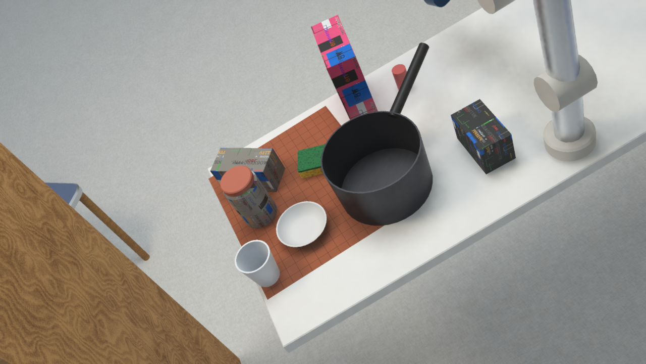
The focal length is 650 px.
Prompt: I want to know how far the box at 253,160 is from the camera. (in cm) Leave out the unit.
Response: 139.4

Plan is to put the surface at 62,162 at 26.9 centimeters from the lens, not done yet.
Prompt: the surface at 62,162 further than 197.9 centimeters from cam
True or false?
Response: true

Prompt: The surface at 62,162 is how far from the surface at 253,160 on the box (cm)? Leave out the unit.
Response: 201.6

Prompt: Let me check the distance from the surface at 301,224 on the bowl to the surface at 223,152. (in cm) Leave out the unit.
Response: 25.3

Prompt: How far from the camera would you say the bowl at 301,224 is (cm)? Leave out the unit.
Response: 133.6

